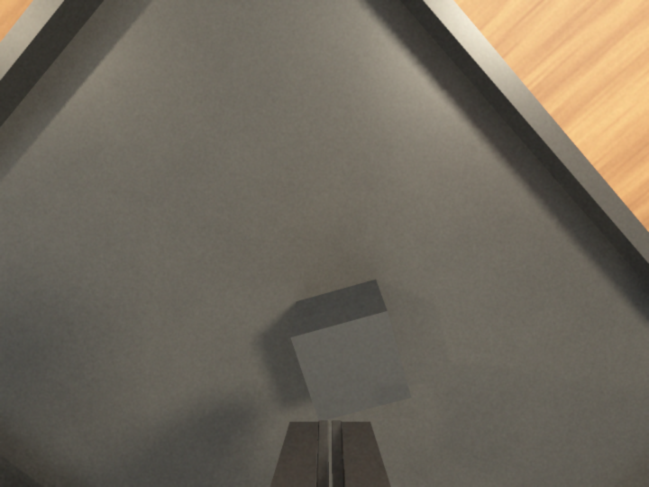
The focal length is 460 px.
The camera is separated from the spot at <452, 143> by 6.3 in.
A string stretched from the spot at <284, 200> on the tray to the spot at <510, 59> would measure 3.6 in.
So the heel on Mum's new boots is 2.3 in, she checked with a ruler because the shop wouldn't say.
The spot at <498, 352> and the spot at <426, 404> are 1.4 in apart.
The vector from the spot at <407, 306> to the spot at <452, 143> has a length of 2.4 in.
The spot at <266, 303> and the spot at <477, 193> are 3.4 in apart.
